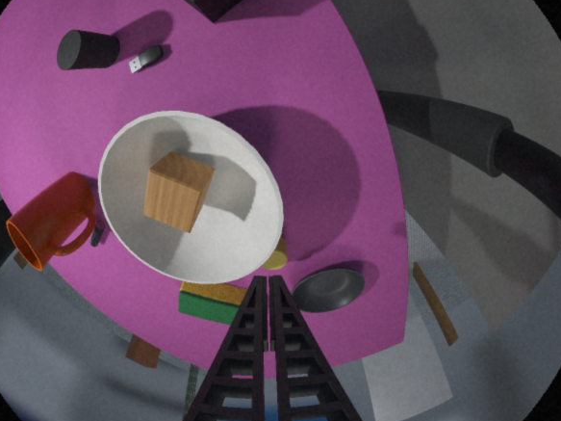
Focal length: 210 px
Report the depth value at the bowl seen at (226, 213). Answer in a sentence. The distance from the camera to the bowl seen at (226, 213) is 198 mm.
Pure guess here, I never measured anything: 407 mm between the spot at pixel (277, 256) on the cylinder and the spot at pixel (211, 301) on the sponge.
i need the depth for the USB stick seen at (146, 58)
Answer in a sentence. The camera sees the USB stick seen at (146, 58) at a depth of 109 mm.
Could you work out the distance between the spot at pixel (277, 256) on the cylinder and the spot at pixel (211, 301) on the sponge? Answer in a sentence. A straight line from the spot at pixel (277, 256) on the cylinder to the spot at pixel (211, 301) on the sponge would be 112 mm long.
